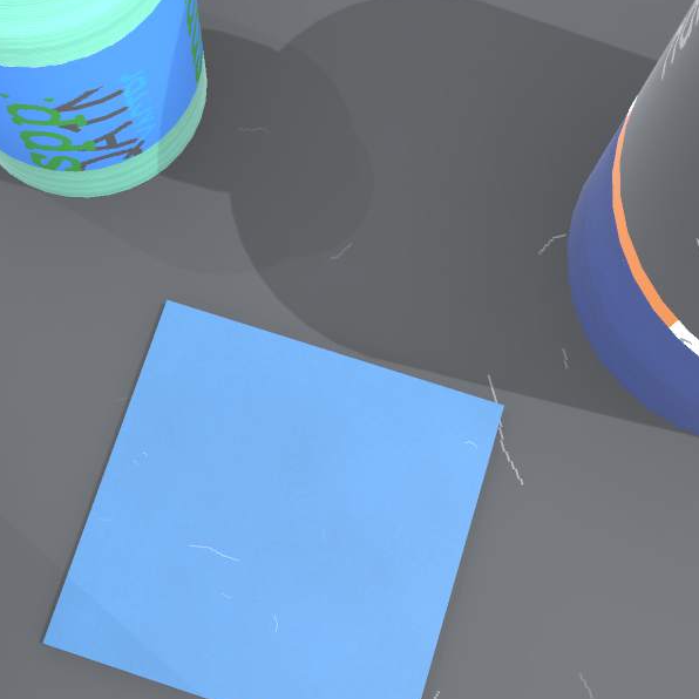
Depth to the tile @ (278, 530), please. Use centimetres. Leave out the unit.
25.5
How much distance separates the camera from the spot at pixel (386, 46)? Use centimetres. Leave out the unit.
28.4
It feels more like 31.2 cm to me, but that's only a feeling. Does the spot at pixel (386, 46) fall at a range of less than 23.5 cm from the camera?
no
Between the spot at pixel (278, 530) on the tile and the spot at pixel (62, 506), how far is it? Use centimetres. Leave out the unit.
4.3
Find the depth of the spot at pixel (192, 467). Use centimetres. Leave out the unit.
25.7
